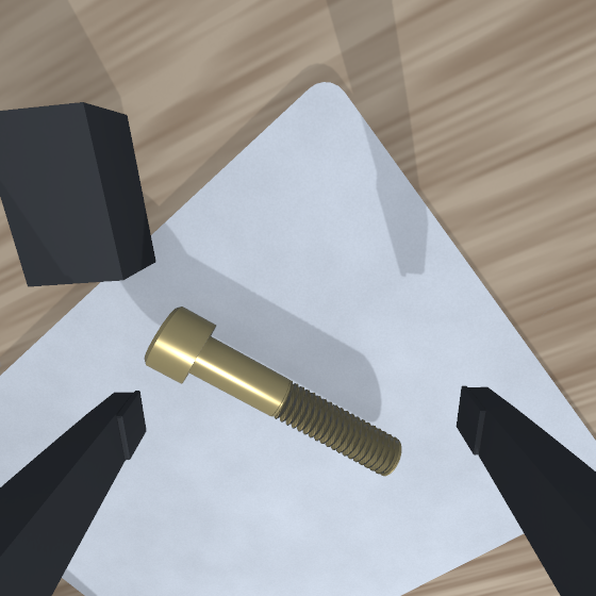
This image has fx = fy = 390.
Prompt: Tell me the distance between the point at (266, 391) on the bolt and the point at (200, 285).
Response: 0.047 m

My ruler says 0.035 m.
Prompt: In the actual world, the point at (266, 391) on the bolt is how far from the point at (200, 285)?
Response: 0.035 m

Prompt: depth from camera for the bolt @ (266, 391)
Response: 0.105 m

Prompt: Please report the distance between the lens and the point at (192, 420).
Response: 0.126 m

